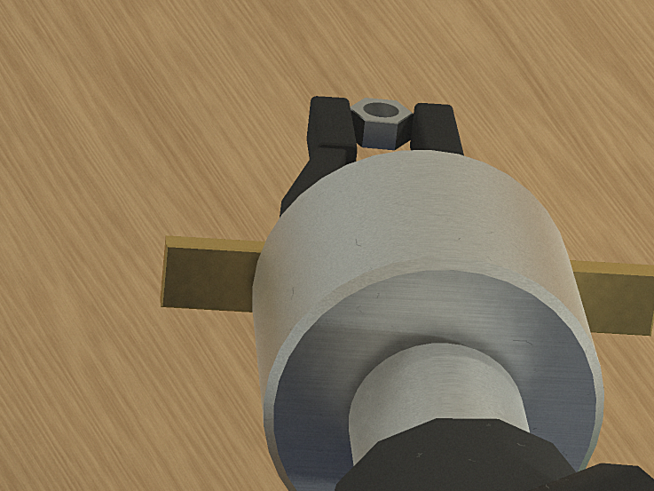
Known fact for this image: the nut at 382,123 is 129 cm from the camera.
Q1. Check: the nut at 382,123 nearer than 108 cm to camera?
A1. No.

